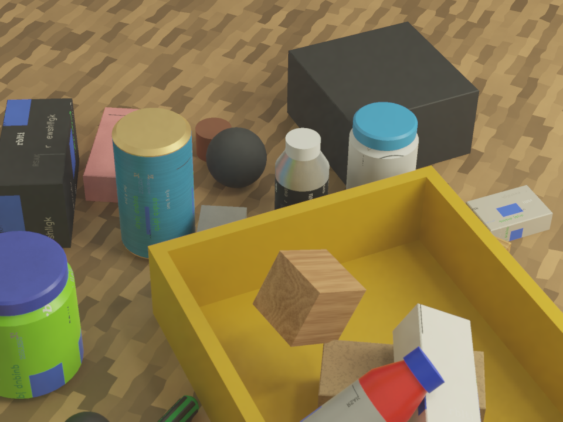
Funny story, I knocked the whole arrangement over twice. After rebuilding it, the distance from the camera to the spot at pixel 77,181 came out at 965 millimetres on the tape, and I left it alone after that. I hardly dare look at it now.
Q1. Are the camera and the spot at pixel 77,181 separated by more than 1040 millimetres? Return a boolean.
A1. false

